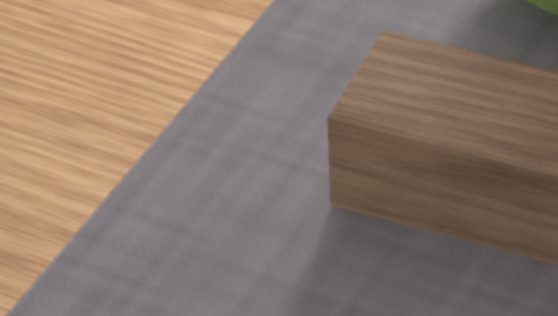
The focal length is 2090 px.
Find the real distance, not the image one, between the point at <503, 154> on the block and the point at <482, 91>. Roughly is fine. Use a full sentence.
The Euclidean distance from the point at <503, 154> on the block to the point at <482, 91> measures 2 cm.
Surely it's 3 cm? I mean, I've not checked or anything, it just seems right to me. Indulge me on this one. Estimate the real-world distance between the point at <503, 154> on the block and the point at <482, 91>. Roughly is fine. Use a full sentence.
A straight line from the point at <503, 154> on the block to the point at <482, 91> would be 2 cm long.
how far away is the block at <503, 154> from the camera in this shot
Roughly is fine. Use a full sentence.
The camera sees the block at <503, 154> at a depth of 41 cm.
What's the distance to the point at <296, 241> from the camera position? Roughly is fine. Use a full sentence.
Seen from the camera, the point at <296, 241> lies at a depth of 43 cm.
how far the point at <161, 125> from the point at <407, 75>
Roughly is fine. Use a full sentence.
The Euclidean distance from the point at <161, 125> to the point at <407, 75> measures 114 cm.
